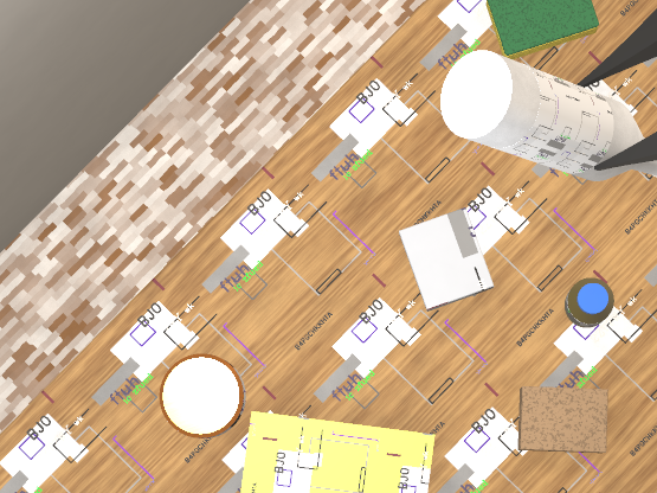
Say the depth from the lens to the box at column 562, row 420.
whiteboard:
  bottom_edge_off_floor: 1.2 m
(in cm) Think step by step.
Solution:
Physical size: about 8.6 cm
Edge pixels: (518, 418), (606, 421)
Size in pixels = sqrt((606 - 518)^2 + (421 - 418)^2) = 88 px
Focal length: about 2310 px
Depth = focal length * physical size / size in pixels = 2310 * 8.6 / 88 = 225.8 cm
